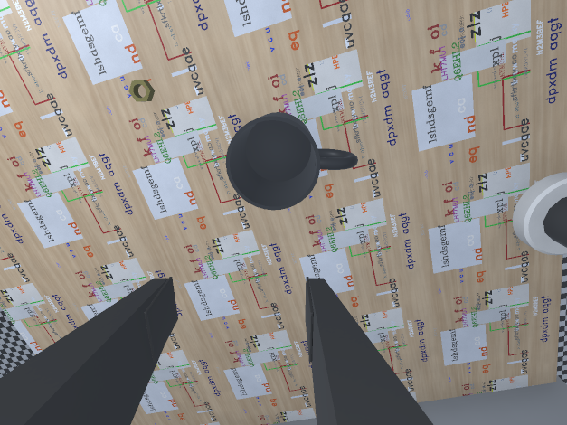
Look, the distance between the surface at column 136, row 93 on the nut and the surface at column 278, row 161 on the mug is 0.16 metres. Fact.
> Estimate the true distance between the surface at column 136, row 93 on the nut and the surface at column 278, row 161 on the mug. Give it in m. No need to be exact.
Straight line: 0.16 metres.
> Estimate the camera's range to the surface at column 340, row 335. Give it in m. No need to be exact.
It's 0.06 metres away.
